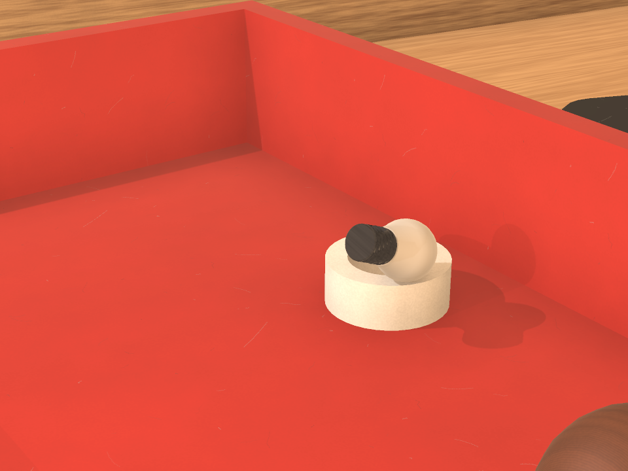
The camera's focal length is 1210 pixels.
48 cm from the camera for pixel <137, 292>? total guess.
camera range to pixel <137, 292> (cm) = 48.4
